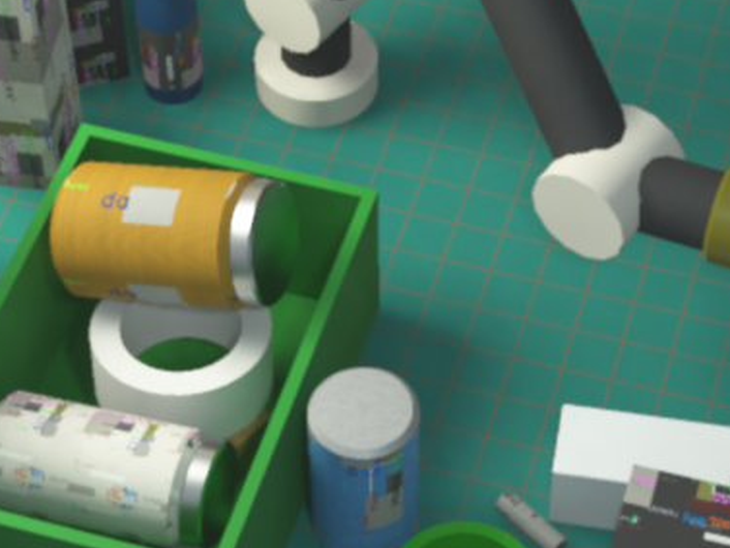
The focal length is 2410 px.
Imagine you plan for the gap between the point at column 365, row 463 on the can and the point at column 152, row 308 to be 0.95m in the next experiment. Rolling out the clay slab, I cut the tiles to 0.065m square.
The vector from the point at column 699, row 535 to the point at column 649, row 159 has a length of 0.23m.
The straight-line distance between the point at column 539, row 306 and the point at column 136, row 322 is 0.28m.
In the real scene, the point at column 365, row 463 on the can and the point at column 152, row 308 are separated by 0.21m, point to point.
